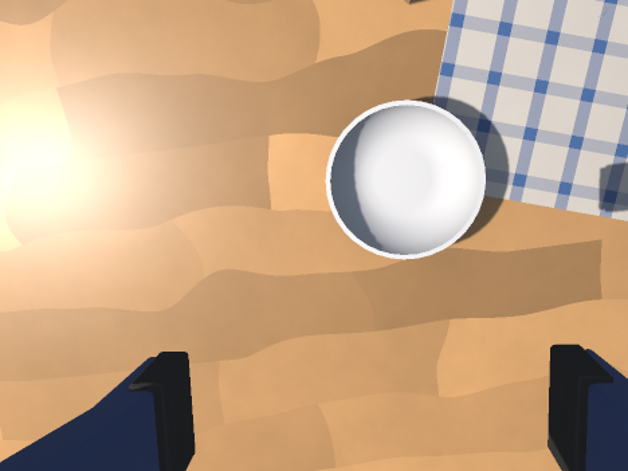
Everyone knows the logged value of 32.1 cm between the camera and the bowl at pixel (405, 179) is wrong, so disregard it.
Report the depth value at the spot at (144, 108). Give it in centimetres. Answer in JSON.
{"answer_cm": 38.6}
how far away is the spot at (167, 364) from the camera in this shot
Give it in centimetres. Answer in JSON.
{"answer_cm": 13.1}
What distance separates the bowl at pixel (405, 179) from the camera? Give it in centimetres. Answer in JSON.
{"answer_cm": 37.7}
